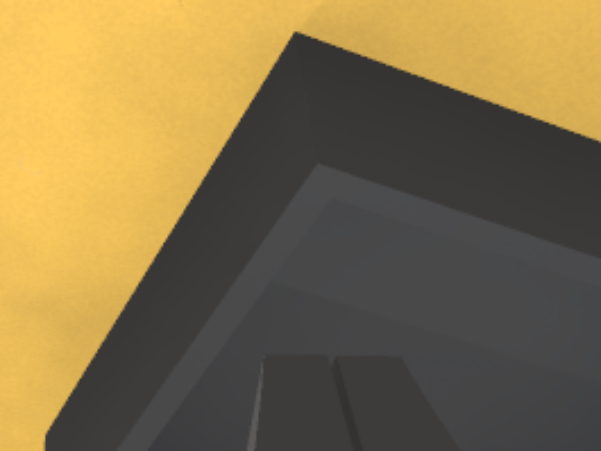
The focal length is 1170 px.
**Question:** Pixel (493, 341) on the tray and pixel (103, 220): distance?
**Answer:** 8.3 cm

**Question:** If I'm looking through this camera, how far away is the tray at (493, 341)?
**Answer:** 24.5 cm

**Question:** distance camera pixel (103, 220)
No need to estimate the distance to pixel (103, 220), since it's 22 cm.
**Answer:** 22 cm

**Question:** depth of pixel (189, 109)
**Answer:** 20.4 cm

